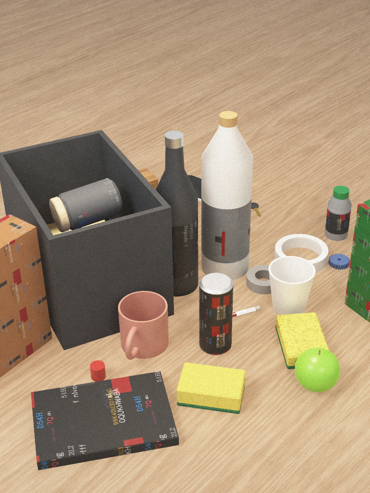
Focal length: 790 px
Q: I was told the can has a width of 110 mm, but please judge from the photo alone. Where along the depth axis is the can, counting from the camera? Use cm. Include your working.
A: Real size ≈ 5.2 cm
Endpoints: (199, 314), (232, 314)
Apparent size = 232 − 199 = 33 px
Depth = focal length × real size / apparent size = 790 × 5.2 / 33 = 124.5 cm
